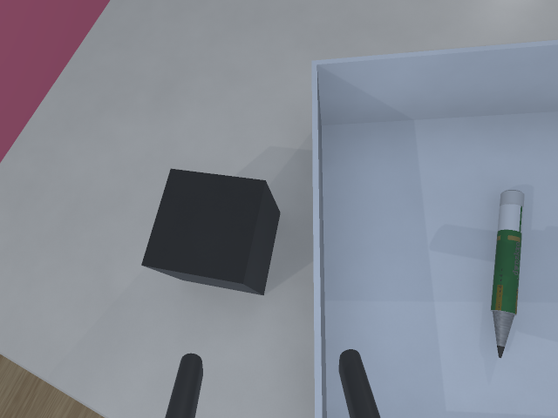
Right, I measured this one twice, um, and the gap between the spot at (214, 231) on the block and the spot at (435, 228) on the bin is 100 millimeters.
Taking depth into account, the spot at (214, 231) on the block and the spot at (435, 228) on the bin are 100 millimeters apart.
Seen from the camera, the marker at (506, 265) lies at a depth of 153 millimeters.
